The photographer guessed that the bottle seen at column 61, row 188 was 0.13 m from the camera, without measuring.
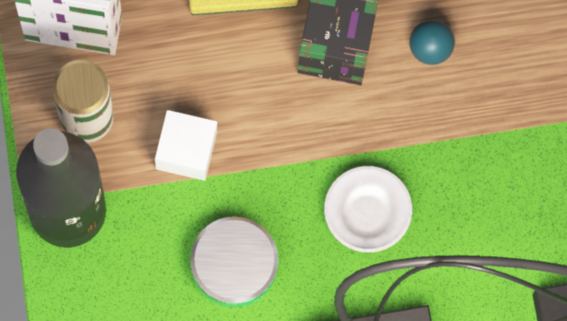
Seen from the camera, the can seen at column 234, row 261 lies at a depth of 2.84 m.
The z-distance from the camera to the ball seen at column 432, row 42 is 2.88 m.
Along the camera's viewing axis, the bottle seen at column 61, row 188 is 2.67 m out.
